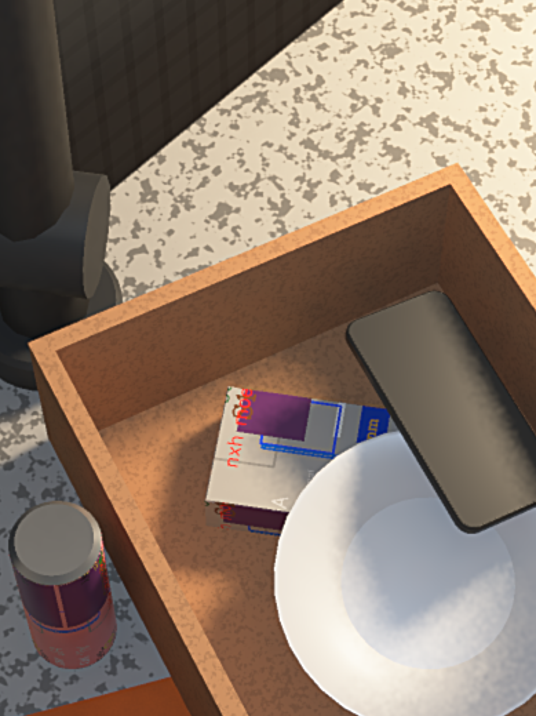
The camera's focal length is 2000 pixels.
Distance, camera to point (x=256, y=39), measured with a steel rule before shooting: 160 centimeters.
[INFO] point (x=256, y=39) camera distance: 160 centimeters
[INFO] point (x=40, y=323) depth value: 132 centimeters
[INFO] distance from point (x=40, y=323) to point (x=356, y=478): 24 centimeters
